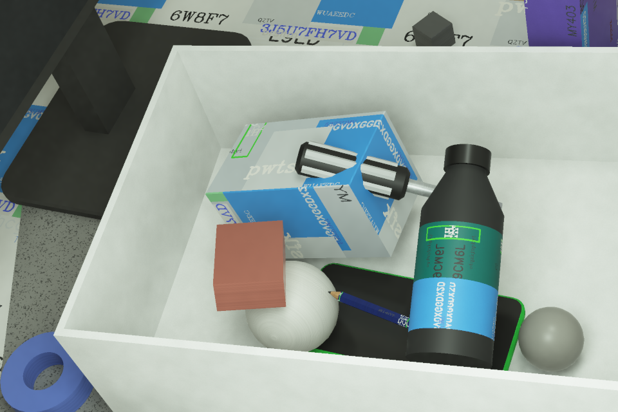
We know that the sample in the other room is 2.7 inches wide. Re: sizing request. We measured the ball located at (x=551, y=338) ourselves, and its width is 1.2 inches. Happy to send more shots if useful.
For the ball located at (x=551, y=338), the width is 1.2 inches.
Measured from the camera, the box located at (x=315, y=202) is 22.3 inches away.
